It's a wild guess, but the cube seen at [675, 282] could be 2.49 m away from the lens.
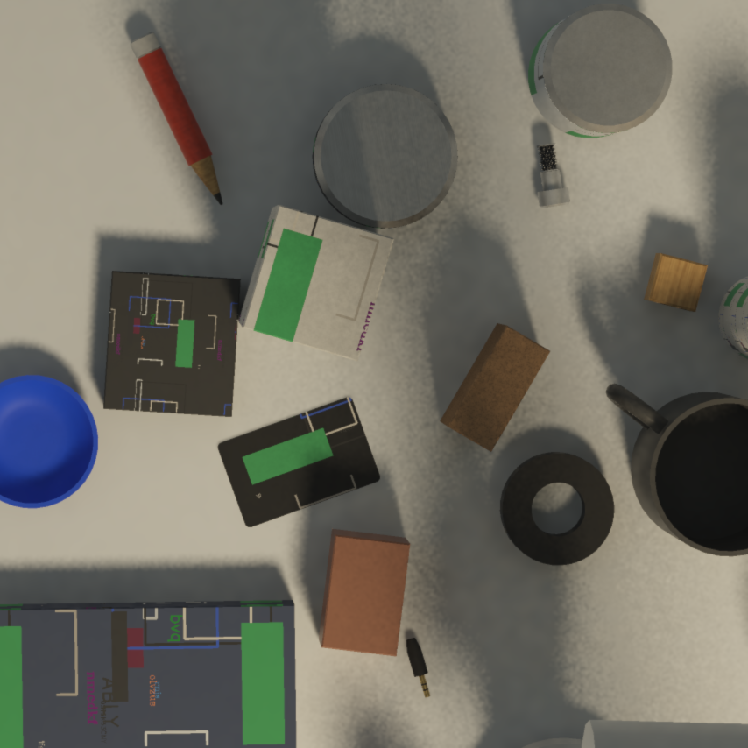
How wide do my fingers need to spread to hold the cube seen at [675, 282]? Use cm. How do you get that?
Depth: about 238.3 cm
Edges: (649, 275), (700, 288)
Size in the image = sqrt((700 - 649)^2 + (288 - 275)^2) = 53 px
Focal length: about 4030 px
True size = depth * size in the image / focal length = 238.3 * 53 / 4030 = 3.1 cm
